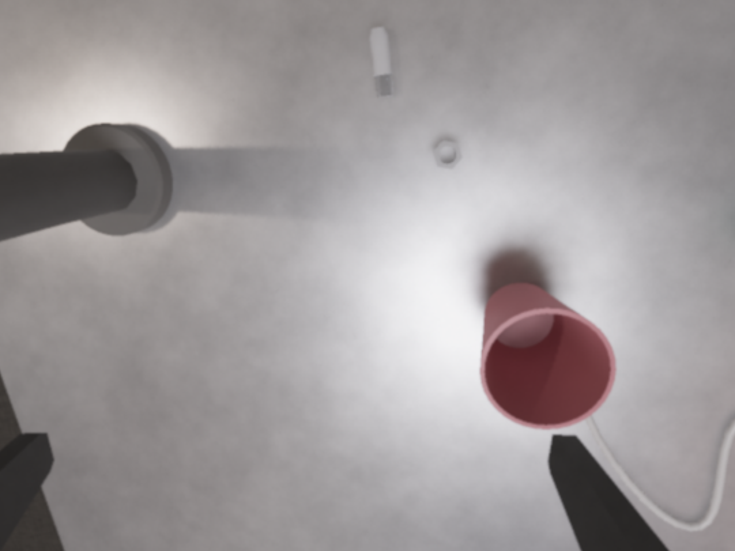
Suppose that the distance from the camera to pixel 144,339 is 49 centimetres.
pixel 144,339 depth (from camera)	49 centimetres.
